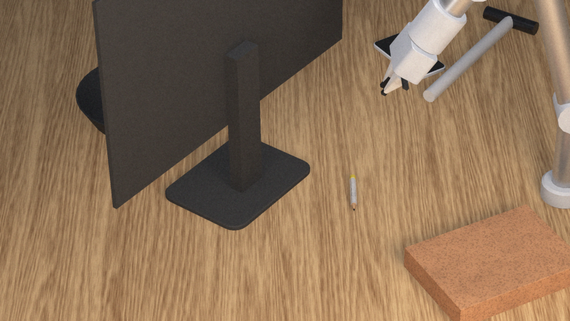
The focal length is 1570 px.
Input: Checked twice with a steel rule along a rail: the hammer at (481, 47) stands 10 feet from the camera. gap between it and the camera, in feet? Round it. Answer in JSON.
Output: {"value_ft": 10}
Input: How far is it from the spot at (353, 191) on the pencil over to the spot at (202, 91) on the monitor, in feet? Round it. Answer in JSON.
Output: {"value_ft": 1}
